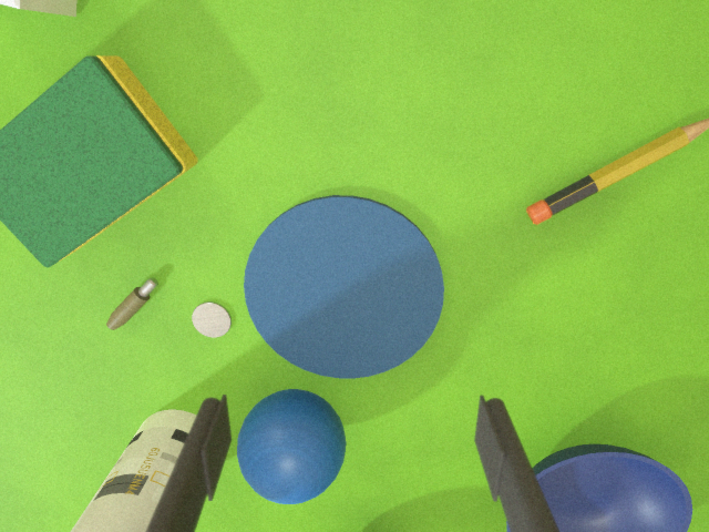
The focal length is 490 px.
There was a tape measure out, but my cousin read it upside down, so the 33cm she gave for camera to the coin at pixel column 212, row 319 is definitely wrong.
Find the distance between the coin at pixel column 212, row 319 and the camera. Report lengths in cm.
26.4
